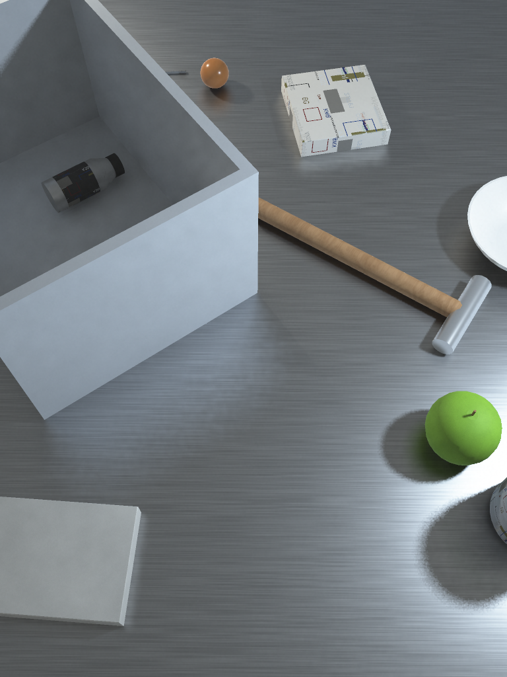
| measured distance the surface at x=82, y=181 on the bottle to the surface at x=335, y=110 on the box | 37 cm |
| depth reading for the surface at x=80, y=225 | 92 cm |
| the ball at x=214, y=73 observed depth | 101 cm |
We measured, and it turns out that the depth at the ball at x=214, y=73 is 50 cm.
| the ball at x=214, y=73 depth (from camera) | 50 cm |
